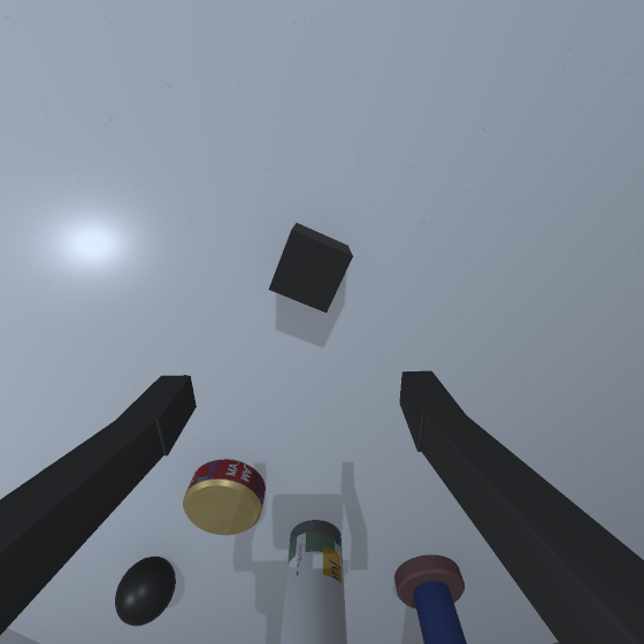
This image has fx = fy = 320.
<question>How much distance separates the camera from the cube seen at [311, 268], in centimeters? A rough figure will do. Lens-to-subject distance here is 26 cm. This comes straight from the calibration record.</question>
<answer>26 cm.</answer>
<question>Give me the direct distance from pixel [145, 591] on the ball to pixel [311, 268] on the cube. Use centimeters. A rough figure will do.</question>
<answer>49 cm.</answer>
